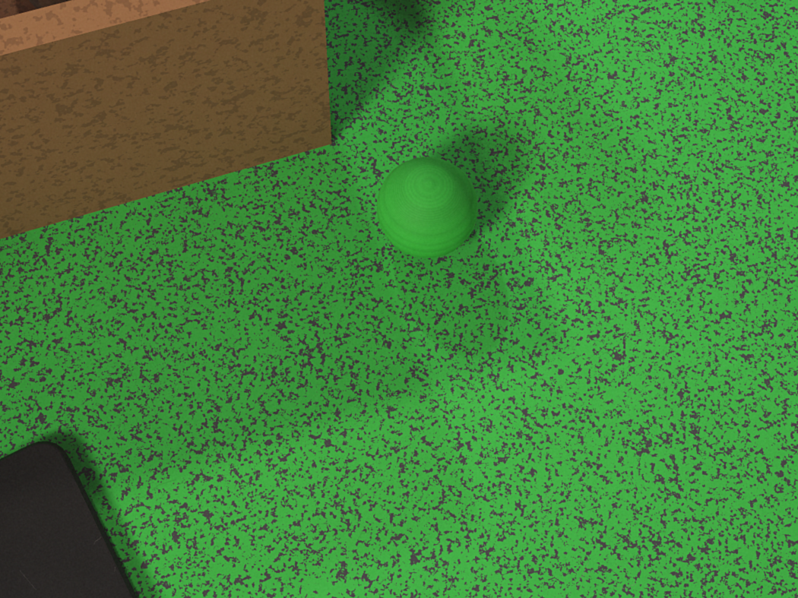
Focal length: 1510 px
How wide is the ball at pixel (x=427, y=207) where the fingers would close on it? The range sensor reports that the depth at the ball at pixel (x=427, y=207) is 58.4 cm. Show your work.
Distance from the camera ≈ 58.4 cm (given)
Edge pixels: (377, 207), (477, 207)
Apparent span = 477 − 377 = 100 px
True span = distance from the camera × apparent span / focal length = 58.4 × 100 / 1510 = 3.9 cm
